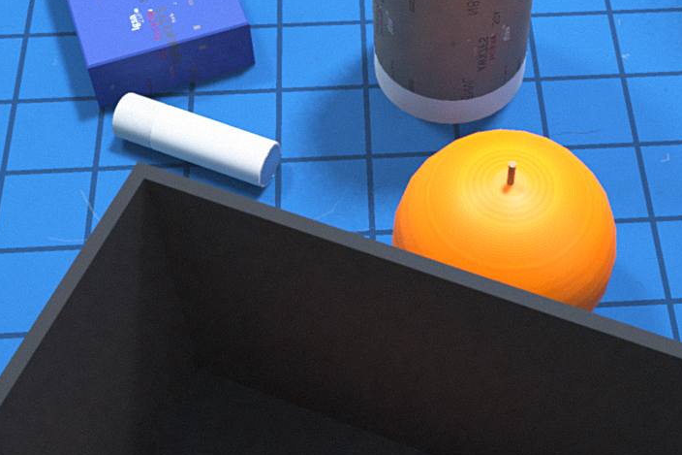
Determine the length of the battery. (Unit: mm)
about 67 mm
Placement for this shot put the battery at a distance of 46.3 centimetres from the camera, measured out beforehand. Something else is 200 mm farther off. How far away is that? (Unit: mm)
663 mm
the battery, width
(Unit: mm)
about 16 mm
